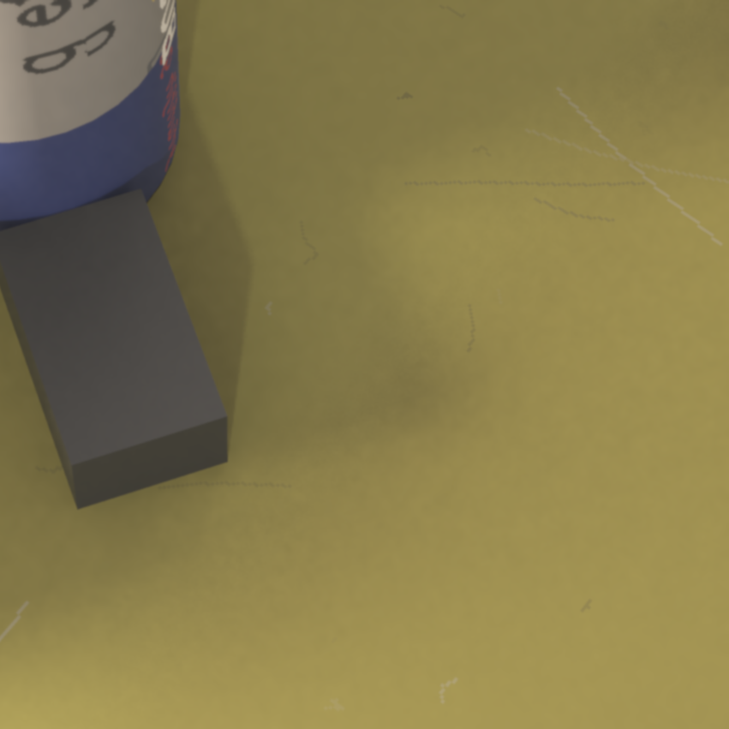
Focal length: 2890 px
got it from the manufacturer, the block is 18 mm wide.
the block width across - 18 mm.
